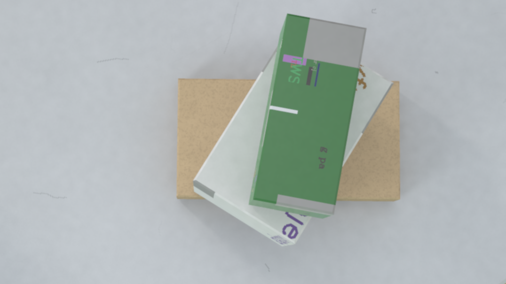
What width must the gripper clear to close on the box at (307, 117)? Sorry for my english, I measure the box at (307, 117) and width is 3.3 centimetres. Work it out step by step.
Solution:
Actual size = 3.3 cm, as given
No estimate is needed, so the answer is 3.3 cm.
